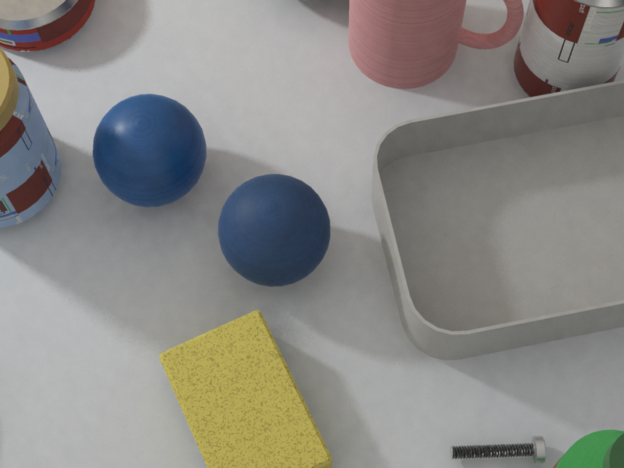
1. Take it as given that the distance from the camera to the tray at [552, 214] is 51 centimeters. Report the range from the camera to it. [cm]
51 cm
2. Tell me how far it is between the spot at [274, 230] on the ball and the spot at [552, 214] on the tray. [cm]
approx. 13.4 cm
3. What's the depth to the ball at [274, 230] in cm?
approx. 46.1 cm
